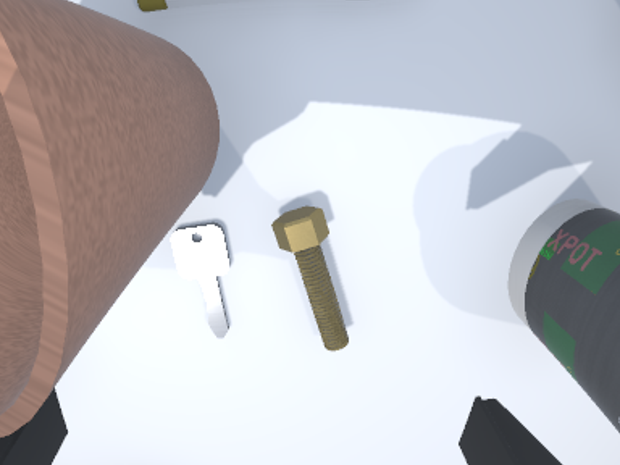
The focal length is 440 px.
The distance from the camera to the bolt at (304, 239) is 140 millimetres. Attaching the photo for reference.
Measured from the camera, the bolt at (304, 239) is 140 millimetres away.
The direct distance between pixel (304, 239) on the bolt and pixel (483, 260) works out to 75 millimetres.
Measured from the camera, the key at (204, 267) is 154 millimetres away.
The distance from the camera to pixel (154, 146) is 68 millimetres.
